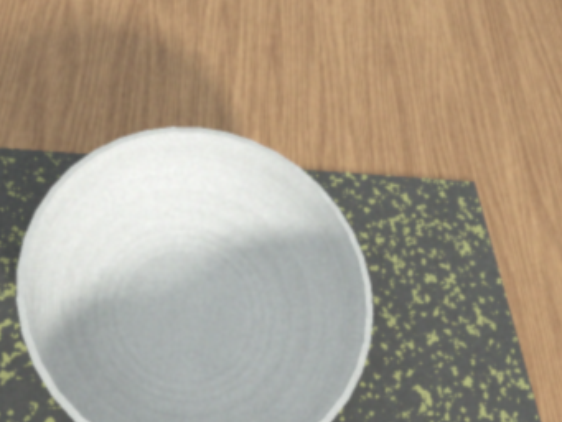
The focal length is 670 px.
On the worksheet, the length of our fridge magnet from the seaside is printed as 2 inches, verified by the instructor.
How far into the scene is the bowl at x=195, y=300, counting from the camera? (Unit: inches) ~14 inches.
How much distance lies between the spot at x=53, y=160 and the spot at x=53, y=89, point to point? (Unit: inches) ~2 inches.
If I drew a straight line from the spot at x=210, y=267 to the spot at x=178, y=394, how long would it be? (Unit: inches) ~3 inches.
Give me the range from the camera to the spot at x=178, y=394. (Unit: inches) ~13 inches.
